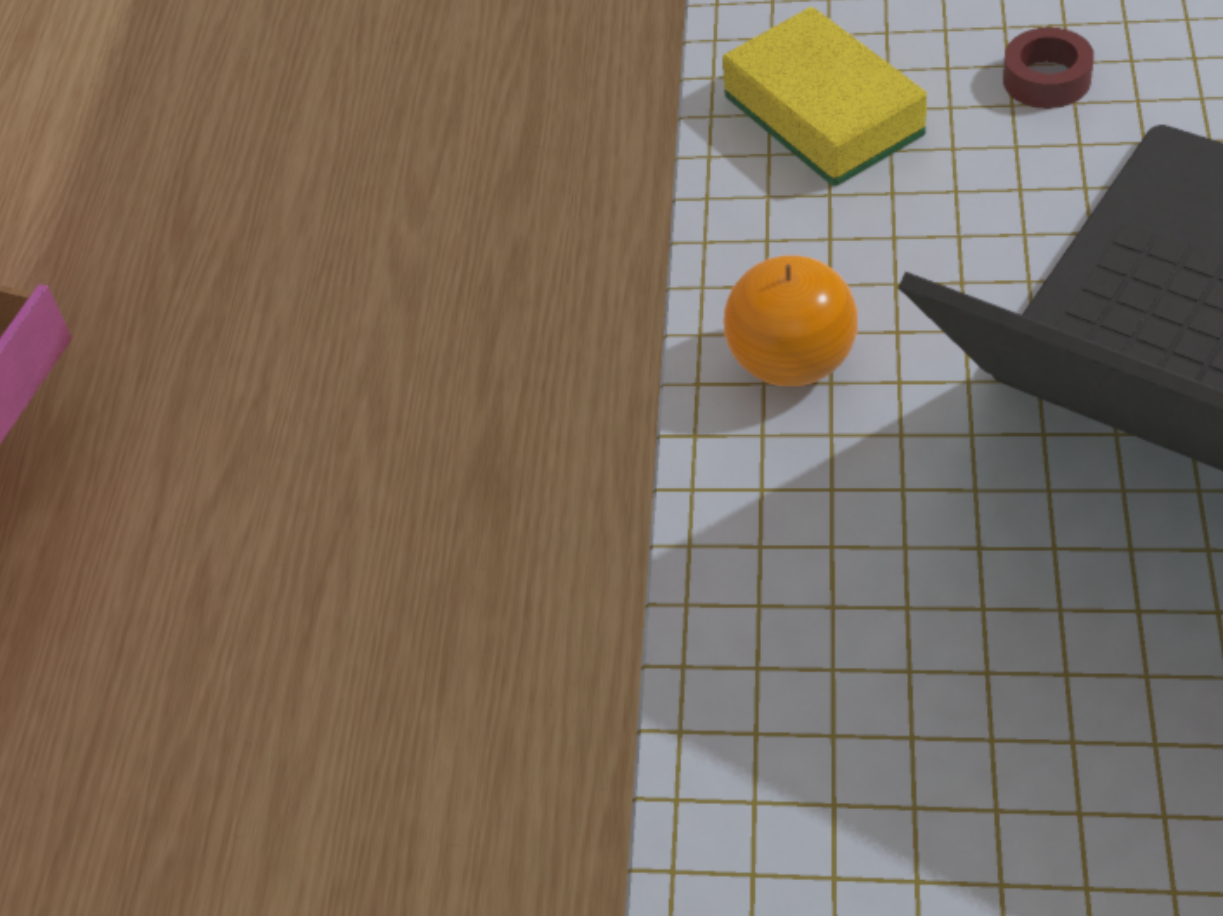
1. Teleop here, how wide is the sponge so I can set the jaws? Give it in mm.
78 mm
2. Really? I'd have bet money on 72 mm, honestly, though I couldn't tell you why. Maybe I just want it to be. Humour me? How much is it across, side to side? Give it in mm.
78 mm
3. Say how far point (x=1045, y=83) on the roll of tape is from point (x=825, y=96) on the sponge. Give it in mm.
126 mm
